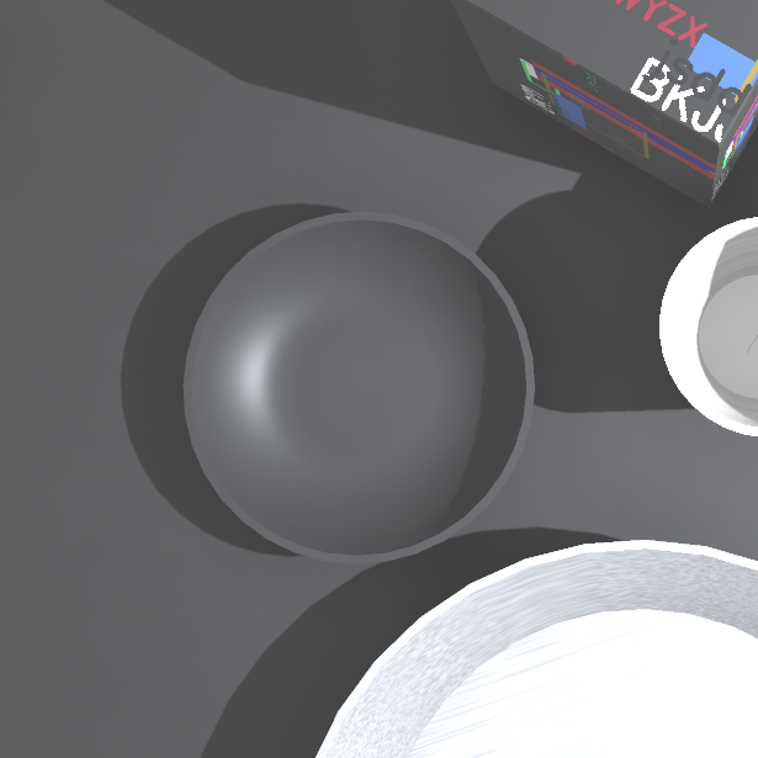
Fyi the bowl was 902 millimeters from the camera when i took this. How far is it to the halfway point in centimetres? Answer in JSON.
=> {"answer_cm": 45.1}
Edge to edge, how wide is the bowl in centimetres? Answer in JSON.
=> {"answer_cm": 14.4}
